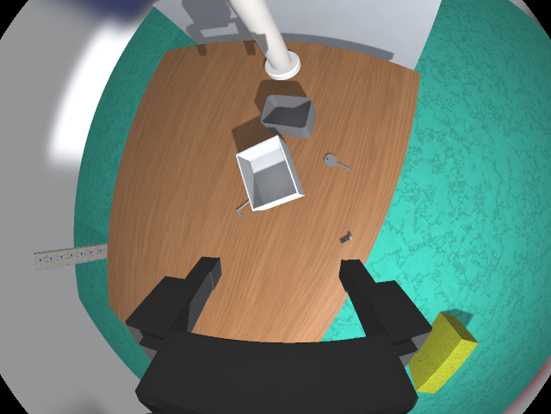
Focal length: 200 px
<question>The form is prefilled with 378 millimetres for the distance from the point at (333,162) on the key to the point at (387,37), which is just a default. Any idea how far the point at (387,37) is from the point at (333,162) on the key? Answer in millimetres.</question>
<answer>444 millimetres.</answer>
